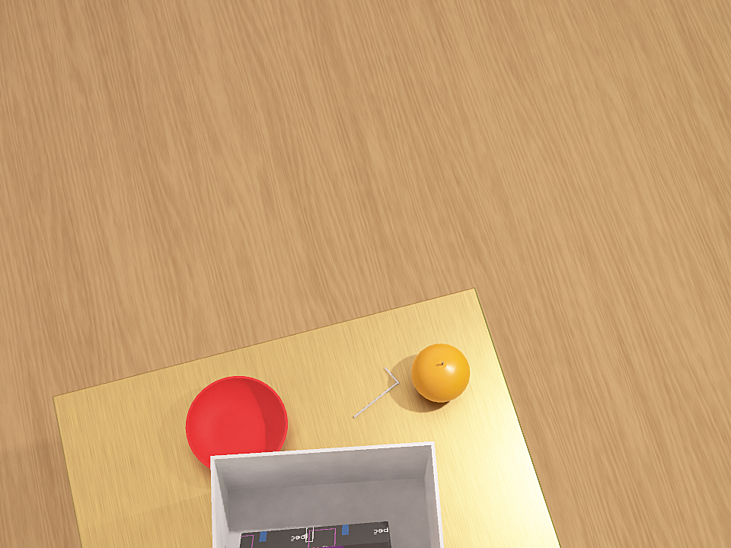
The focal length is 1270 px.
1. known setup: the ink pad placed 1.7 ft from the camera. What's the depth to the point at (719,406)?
About 8.6 ft.
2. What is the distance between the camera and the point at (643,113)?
About 9.5 ft.
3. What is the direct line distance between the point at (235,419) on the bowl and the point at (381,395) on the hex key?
About 0.6 ft.
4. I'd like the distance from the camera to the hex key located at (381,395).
About 5.5 ft.
